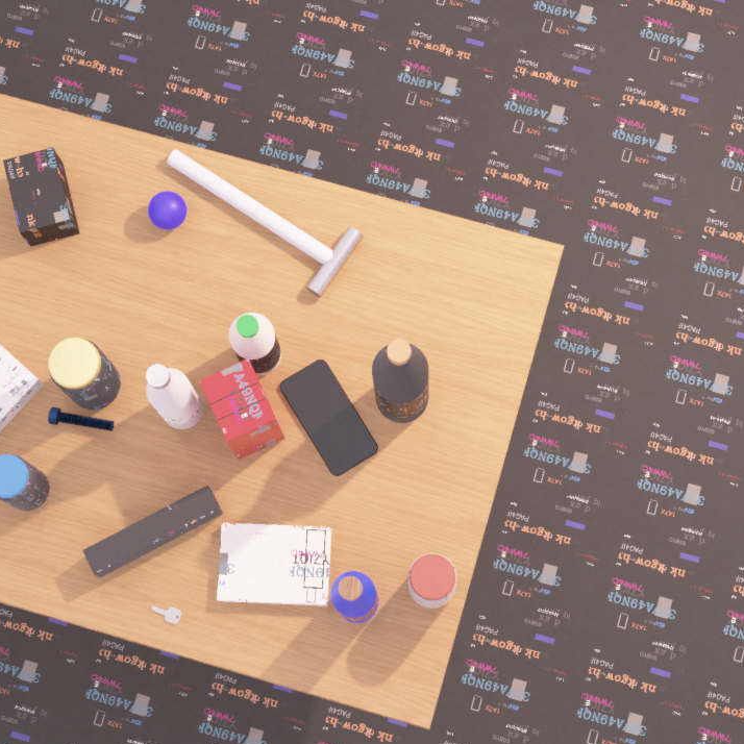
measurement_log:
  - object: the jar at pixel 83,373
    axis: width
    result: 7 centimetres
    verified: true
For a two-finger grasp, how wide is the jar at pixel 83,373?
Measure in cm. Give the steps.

Physical size = 7.0 cm (your figure)
No estimate is needed, so the answer is 7.0 cm.
